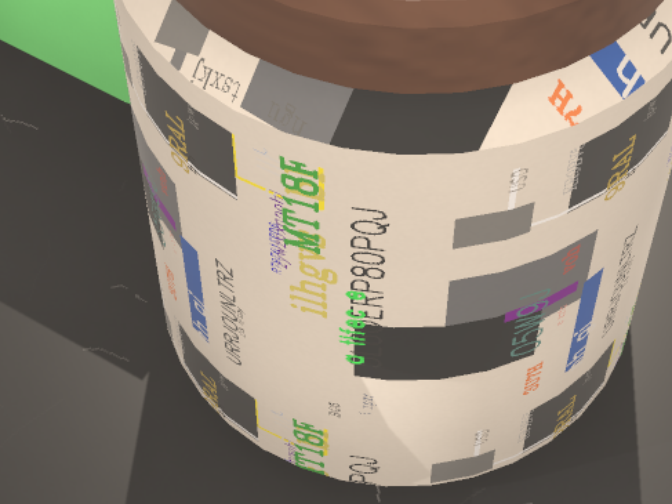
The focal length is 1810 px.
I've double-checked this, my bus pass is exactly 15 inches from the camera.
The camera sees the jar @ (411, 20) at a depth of 7.3 inches.
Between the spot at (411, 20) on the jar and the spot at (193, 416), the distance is 4.5 inches.
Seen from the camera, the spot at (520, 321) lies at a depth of 9.2 inches.
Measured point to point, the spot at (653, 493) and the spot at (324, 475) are 2 inches apart.
